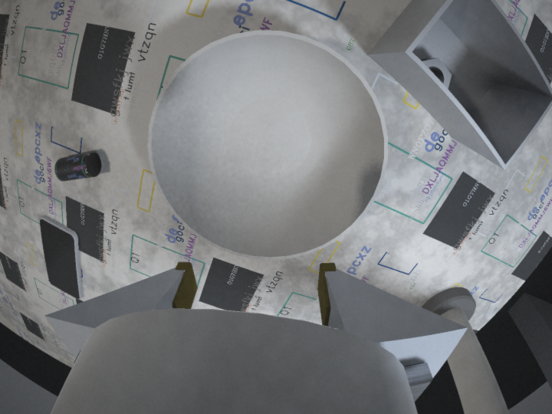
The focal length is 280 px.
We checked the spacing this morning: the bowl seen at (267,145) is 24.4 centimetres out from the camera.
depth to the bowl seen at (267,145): 24.4 centimetres
